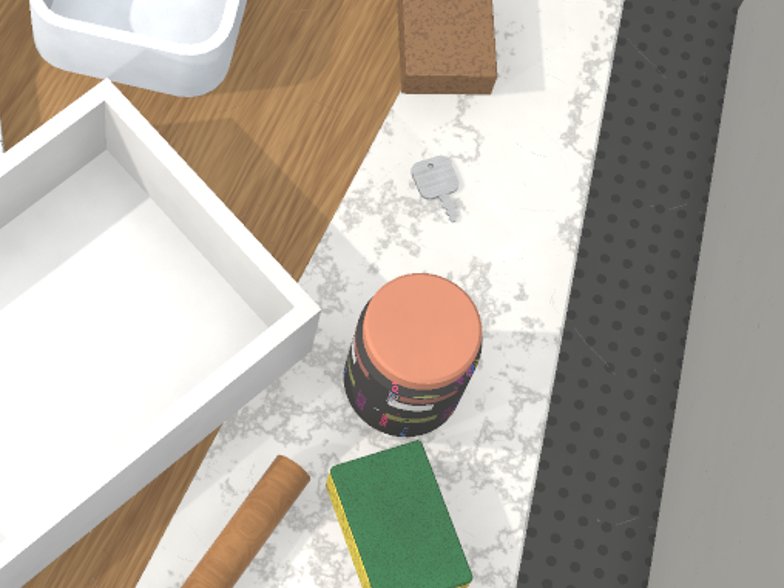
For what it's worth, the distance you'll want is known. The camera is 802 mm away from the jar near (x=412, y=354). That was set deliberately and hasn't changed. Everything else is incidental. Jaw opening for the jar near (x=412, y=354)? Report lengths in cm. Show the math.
Distance from the camera = 80.2 cm (as stated)
Endpoints: (353, 335), (470, 374)
Apparent size = sqrt((470 - 353)^2 + (374 - 335)^2) = 123 px
Focal length: about 1930 px
Real size = distance from the camera * apparent size / focal length = 80.2 * 123 / 1930 = 5.1 cm
